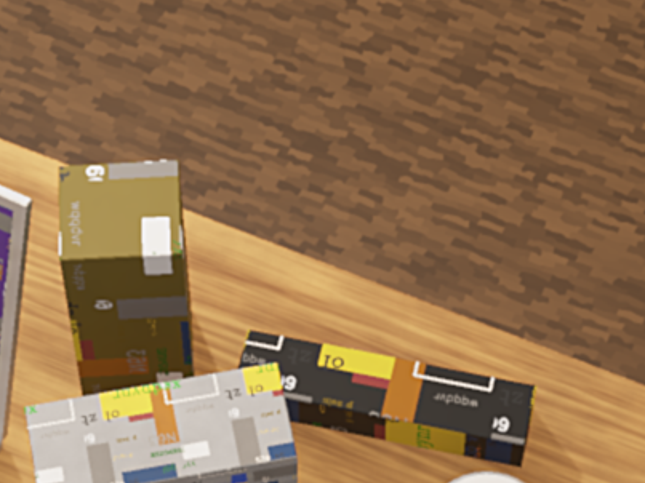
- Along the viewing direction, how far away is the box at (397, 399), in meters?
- about 1.95 metres
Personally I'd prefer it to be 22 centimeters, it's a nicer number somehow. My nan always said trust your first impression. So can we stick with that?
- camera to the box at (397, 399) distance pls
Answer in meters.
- about 1.95 metres
